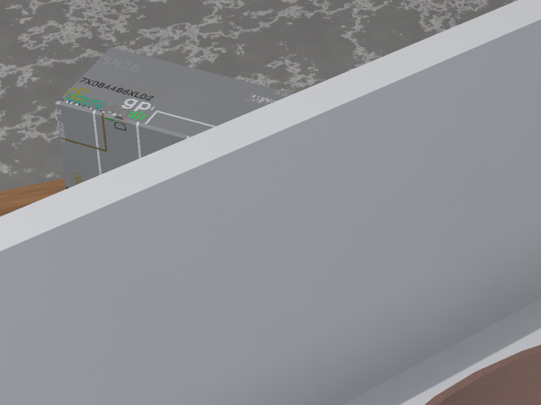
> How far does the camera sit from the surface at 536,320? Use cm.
52.5 cm
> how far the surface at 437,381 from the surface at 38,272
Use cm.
16.5 cm
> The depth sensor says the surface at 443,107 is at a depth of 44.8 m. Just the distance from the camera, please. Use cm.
I think there's been a mix-up: it looks like 44.8 cm, not 44.8 m.
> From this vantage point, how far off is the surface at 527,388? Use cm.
38.1 cm
